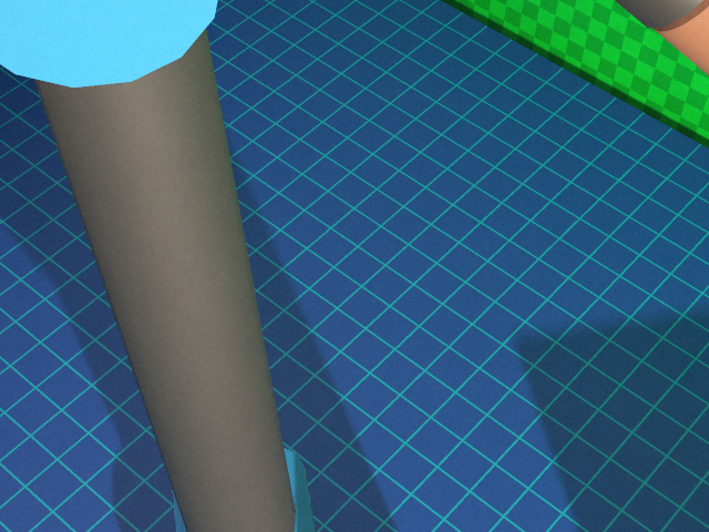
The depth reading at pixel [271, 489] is 47.3 cm.
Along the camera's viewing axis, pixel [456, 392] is 72 cm out.
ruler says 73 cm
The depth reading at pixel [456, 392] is 73 cm.
